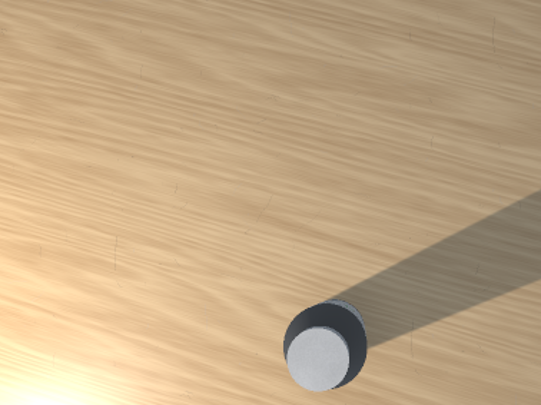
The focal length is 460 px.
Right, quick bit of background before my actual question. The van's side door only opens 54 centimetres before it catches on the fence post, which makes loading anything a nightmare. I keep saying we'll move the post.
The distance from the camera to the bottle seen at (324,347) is 21.3 centimetres.
